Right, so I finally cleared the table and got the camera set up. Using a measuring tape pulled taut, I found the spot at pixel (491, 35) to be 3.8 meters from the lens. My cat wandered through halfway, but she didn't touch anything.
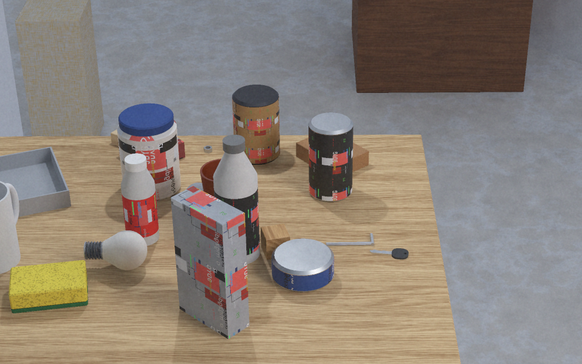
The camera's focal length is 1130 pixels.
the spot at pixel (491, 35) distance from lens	3.8 meters
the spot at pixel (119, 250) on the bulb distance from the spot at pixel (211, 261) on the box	0.2 meters
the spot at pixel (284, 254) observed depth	1.5 meters
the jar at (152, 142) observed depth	1.6 meters
